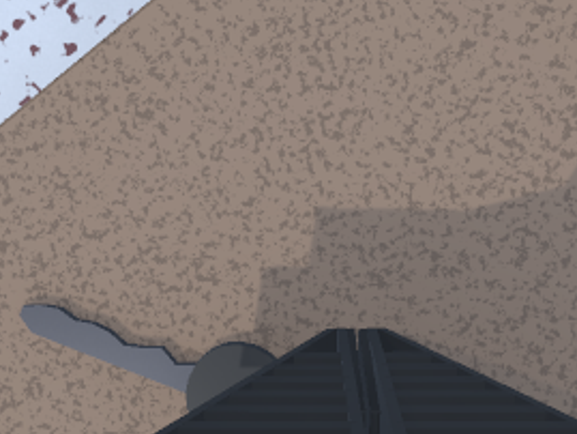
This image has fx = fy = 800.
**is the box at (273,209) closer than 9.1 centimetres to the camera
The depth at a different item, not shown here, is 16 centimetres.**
No

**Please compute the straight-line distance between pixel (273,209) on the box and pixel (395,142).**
2.4 centimetres

